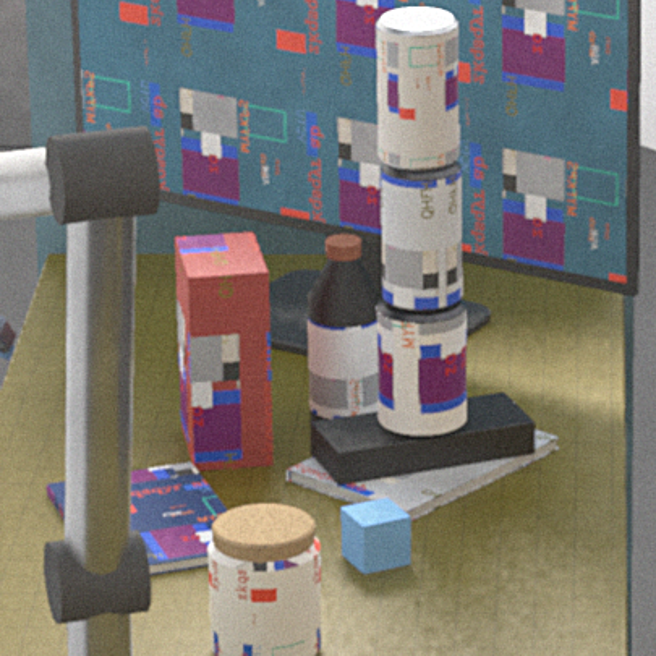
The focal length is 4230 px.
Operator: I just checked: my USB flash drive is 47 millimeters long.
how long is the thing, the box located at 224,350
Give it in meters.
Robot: 0.2 metres
